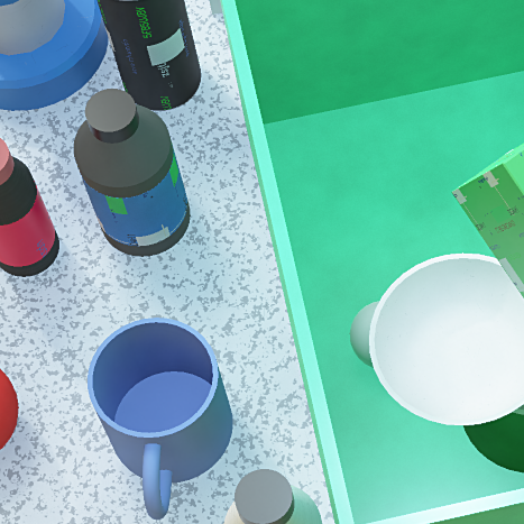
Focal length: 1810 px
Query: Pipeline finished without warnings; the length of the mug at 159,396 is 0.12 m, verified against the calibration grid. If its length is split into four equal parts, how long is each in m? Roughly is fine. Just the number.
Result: 0.03
